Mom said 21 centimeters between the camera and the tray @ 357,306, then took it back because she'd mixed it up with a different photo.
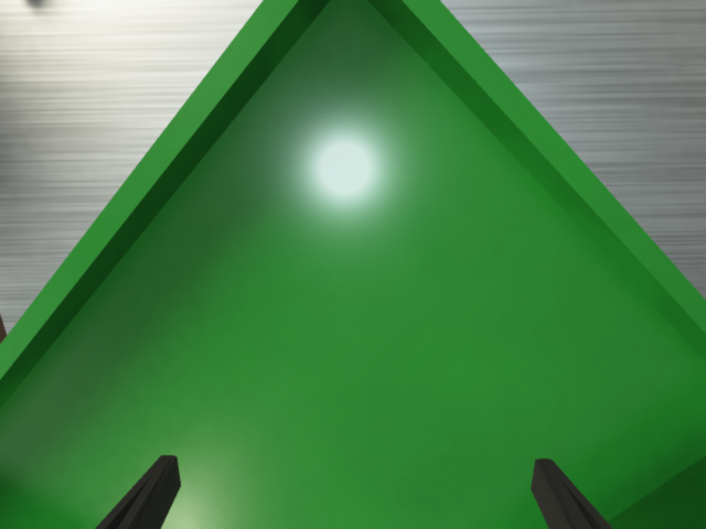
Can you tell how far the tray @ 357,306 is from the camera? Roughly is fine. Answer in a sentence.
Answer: It's 18 centimeters away.
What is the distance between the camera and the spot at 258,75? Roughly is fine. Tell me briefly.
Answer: 13 centimeters.
